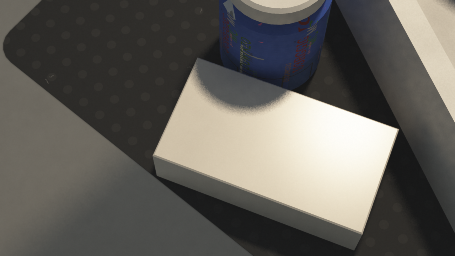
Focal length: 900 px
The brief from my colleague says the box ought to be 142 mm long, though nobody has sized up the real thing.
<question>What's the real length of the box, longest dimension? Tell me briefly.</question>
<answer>118 mm, roughly.</answer>
